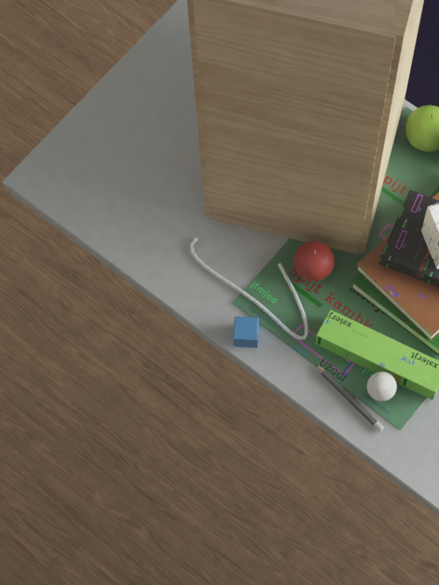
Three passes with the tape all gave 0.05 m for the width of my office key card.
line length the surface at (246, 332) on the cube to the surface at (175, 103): 0.42 m
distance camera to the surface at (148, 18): 3.34 m
